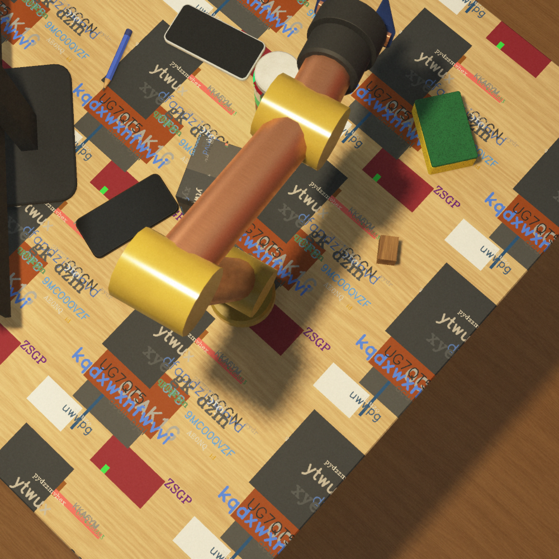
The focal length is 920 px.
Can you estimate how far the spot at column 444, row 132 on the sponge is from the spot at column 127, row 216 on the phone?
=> about 48.3cm
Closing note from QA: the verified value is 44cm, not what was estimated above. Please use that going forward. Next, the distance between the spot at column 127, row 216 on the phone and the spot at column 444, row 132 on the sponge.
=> 44cm
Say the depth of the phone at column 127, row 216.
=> about 123.3cm
